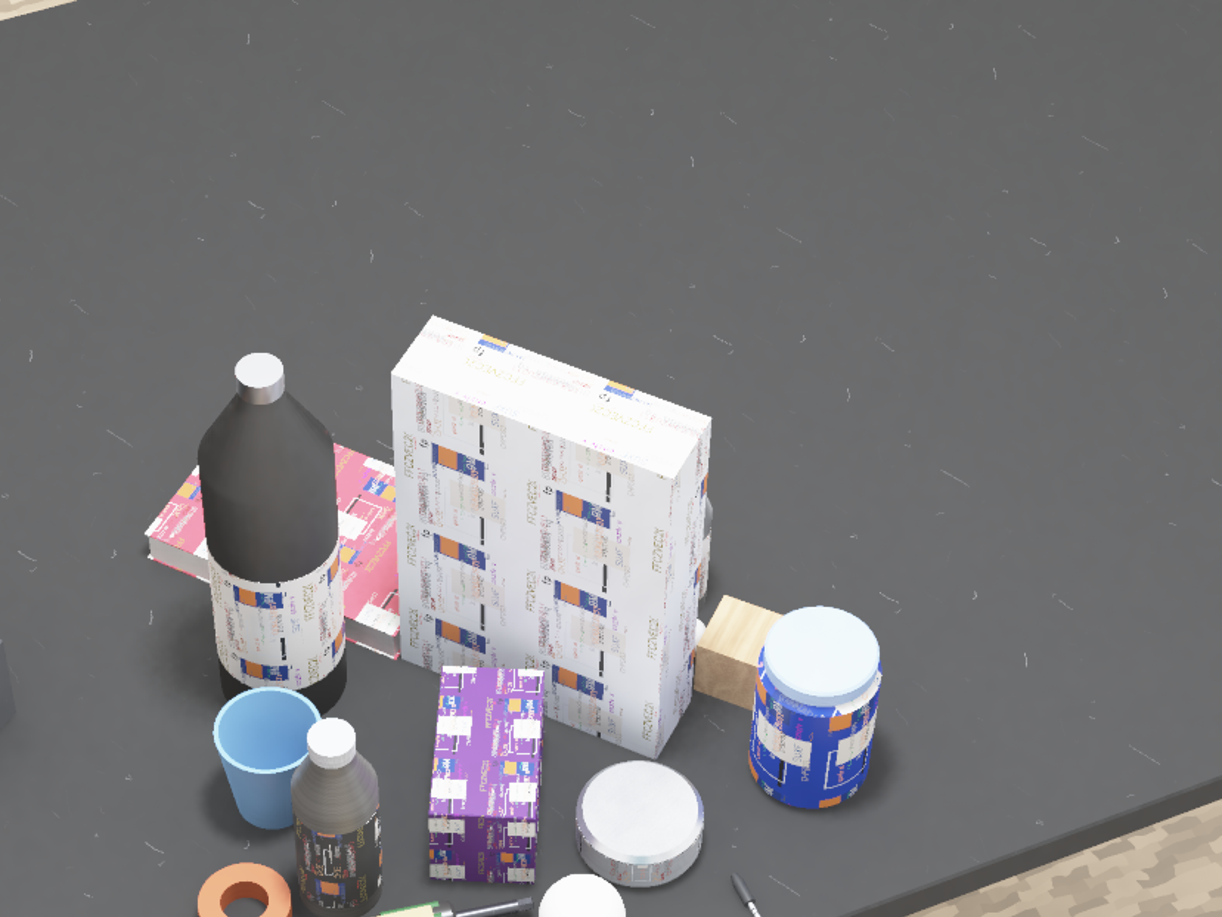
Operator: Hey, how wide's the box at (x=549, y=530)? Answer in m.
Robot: 0.21 m, roughly.
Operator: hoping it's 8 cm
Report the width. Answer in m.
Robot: 0.21 m
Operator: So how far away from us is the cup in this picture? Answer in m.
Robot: Somewhere near 2.21 m.
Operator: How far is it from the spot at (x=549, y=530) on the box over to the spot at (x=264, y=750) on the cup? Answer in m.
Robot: The distance is about 0.26 m.
